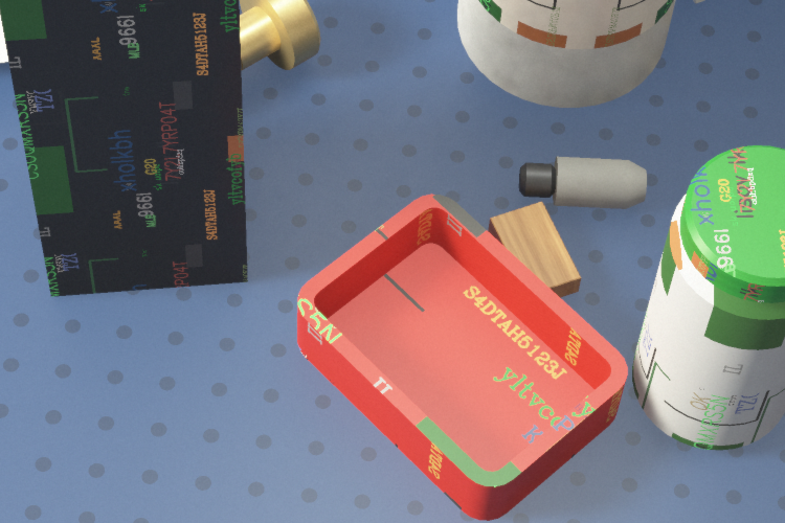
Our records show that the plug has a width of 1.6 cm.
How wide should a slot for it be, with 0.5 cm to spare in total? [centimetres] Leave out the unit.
2.1
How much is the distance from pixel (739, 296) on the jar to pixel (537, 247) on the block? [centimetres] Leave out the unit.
11.9
